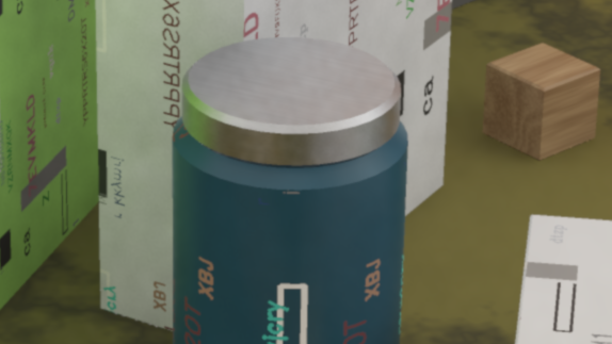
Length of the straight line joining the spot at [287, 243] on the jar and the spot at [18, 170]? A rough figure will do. ~0.16 m
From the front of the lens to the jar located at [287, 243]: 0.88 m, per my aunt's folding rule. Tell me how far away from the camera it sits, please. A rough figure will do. 0.88 m
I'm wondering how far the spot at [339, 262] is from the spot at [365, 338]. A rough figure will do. ~0.03 m
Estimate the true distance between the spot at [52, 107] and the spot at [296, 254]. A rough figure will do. ~0.18 m
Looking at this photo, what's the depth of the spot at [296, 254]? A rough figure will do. ~0.88 m
